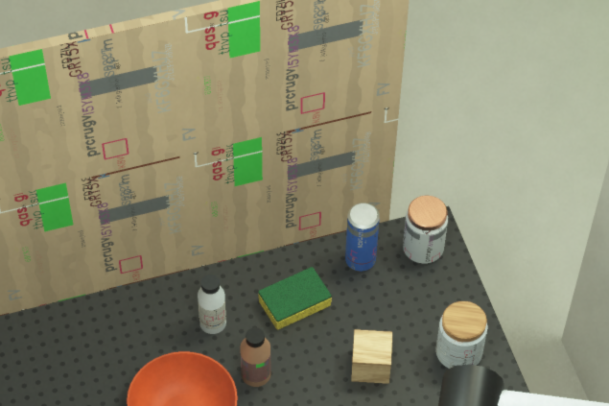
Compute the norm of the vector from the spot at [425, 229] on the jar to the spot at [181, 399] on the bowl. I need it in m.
0.5 meters

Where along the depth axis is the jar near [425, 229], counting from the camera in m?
2.83 meters

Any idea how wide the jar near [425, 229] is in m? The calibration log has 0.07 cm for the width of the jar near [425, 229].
That 0.07 cm doesn't fit this picture. I'd estimate 0.07 meters.

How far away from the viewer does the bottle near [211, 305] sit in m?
2.76 meters

